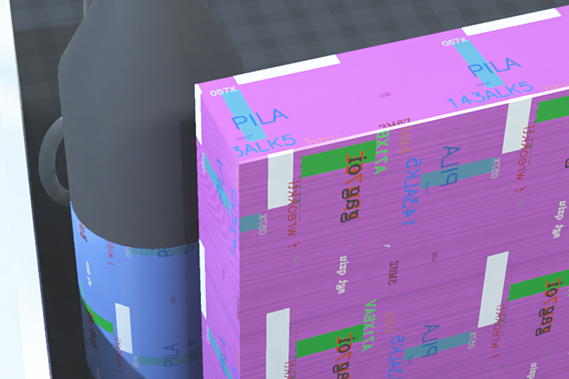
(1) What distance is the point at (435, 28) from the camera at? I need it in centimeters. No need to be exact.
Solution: 116cm
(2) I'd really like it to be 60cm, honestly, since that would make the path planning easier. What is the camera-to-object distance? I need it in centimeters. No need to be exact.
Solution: 116cm
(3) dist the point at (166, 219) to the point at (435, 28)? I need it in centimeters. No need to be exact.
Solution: 48cm
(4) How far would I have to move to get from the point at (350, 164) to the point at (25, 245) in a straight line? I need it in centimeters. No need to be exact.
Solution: 23cm
